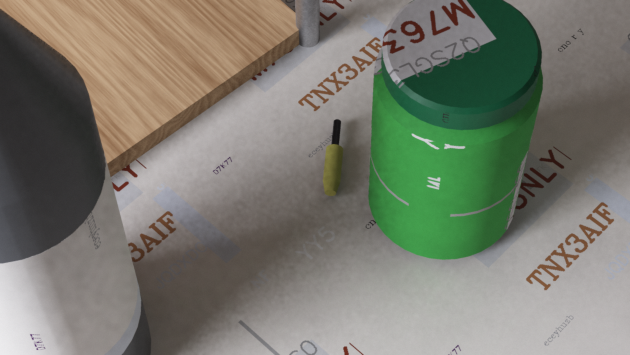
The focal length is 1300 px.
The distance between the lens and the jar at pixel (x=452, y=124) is 54 cm.
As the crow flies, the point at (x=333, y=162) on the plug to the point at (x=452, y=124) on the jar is 12.7 cm.
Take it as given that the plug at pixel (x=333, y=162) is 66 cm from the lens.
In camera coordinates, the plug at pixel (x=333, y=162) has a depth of 66 cm.
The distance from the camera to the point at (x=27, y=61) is 42.7 cm.
